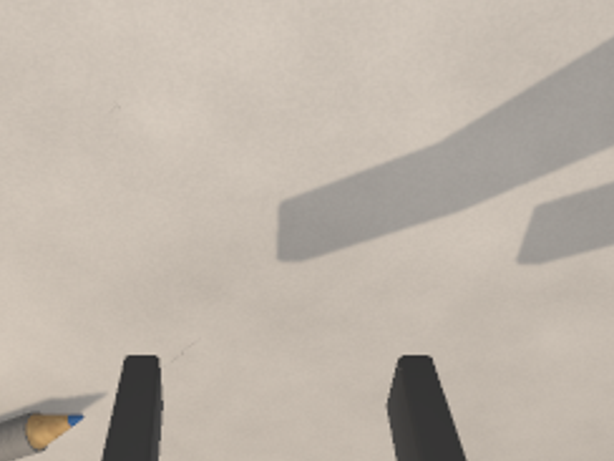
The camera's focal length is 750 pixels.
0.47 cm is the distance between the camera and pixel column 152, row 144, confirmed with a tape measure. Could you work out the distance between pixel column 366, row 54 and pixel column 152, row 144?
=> Approximately 4.1 cm
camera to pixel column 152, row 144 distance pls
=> That 0.47 cm doesn't fit this picture. I'd estimate 13.2 cm.
